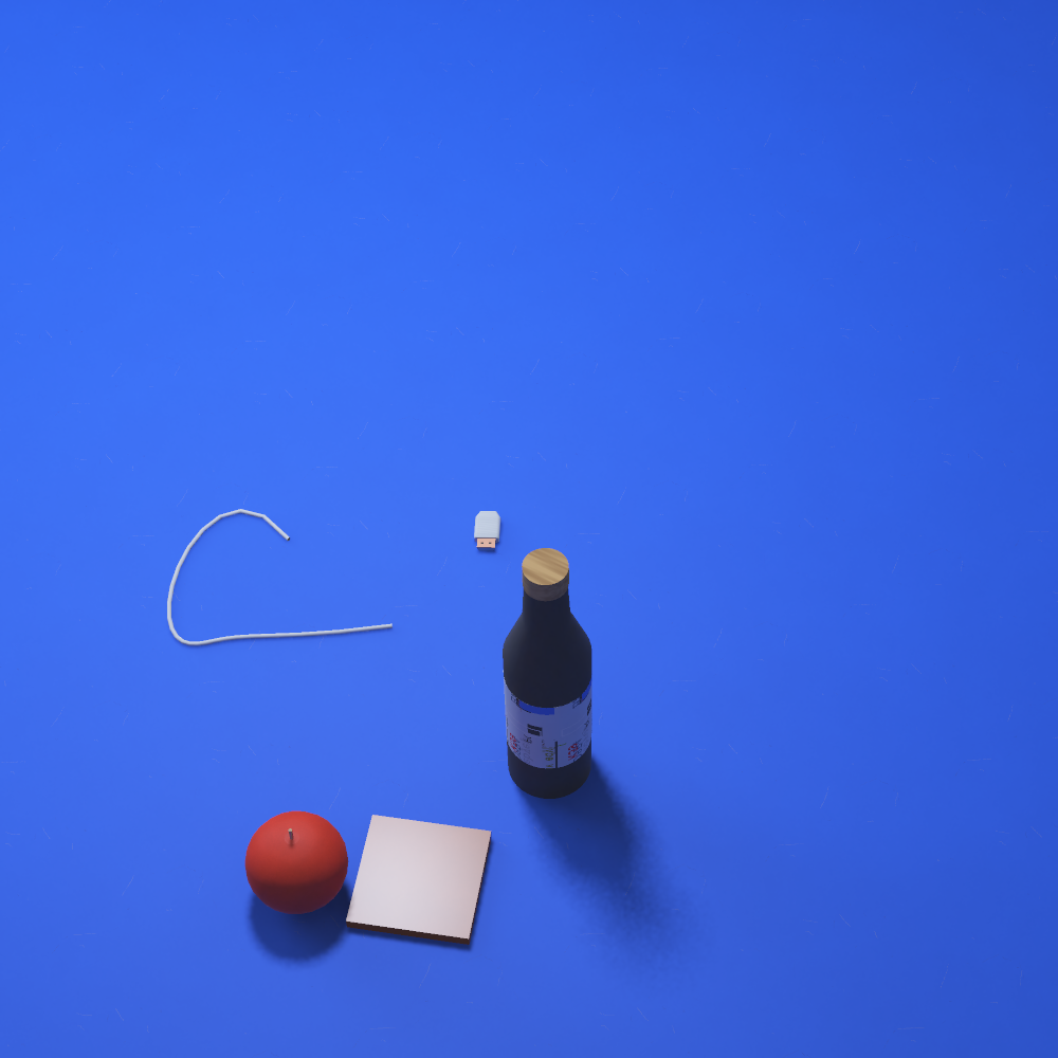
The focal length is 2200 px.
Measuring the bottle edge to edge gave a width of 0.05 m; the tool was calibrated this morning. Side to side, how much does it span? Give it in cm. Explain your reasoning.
Actual span: about 5.0 cm, as given
So the width is 5.0 cm.
